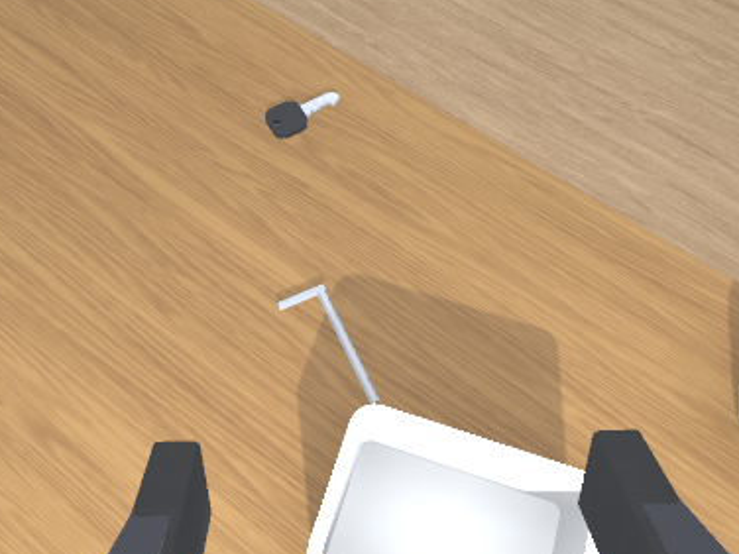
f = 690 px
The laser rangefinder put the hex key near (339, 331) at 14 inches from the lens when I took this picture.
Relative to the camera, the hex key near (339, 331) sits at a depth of 14 inches.
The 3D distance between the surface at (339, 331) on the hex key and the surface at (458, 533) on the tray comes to 4.5 inches.
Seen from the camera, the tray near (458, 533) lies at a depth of 12.4 inches.
